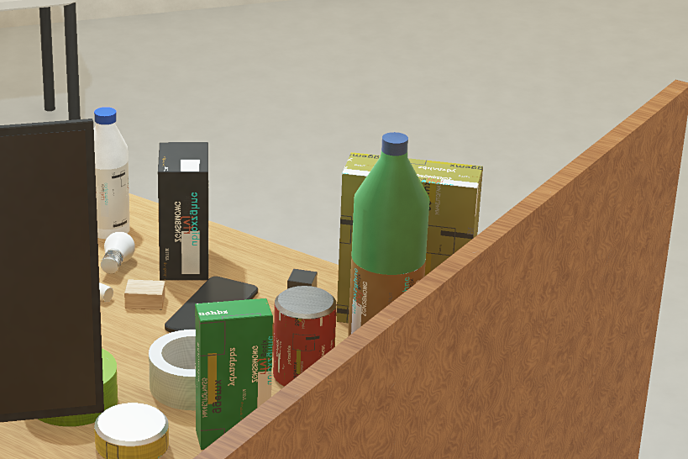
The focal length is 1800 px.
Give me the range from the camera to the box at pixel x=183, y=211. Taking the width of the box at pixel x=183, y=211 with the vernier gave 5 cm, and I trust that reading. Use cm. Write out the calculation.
Actual size = 5.0 cm (as stated)
Edge pixels: (159, 211), (207, 211)
Apparent size = 207 - 159 = 48 px
Distance from the camera = focal length * actual size / apparent size = 1800 * 5.0 / 48 = 187.5 cm
